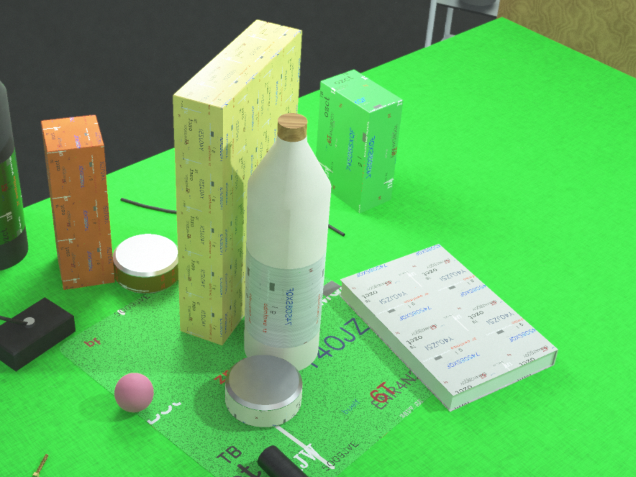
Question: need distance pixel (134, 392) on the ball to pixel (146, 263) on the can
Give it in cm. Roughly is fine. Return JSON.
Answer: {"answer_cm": 22}

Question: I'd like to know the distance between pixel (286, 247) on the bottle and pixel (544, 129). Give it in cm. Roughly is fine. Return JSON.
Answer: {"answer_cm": 72}

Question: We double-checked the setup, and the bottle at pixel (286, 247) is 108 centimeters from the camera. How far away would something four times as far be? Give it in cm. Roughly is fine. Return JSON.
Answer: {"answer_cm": 432}

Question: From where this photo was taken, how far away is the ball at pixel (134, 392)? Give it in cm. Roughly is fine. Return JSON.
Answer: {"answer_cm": 110}

